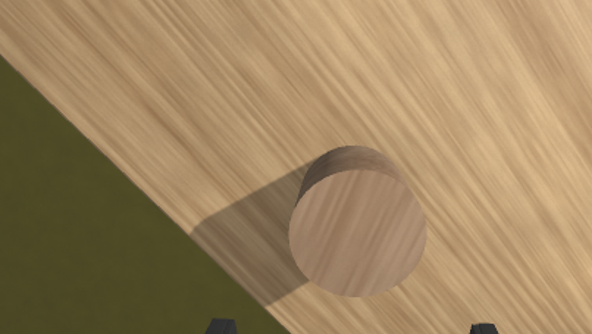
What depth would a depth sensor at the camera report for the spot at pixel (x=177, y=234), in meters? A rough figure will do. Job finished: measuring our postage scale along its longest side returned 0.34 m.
About 1.25 m.
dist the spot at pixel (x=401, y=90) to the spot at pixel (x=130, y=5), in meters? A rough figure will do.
About 0.13 m.
